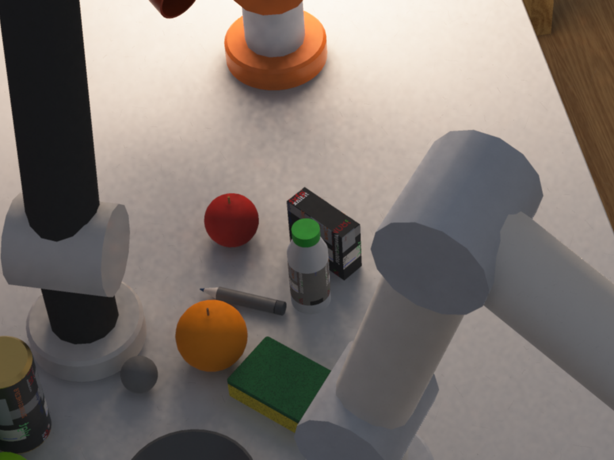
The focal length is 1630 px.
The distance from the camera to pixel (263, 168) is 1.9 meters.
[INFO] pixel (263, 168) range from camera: 1.9 meters
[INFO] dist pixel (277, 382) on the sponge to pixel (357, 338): 0.27 meters
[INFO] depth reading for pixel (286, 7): 1.9 meters
